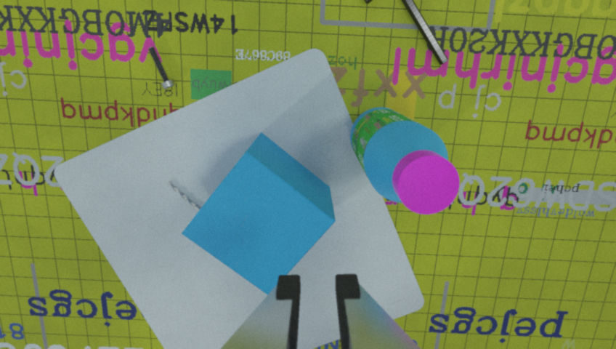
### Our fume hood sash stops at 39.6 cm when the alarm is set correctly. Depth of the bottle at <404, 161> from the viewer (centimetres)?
19 cm

